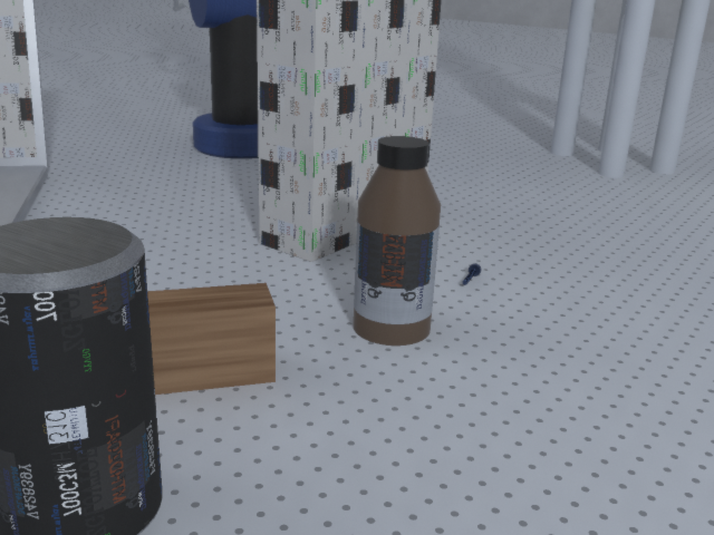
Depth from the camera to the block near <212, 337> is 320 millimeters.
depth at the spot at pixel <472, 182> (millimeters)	653
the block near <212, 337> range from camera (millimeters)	320
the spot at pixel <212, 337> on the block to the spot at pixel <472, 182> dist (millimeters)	385
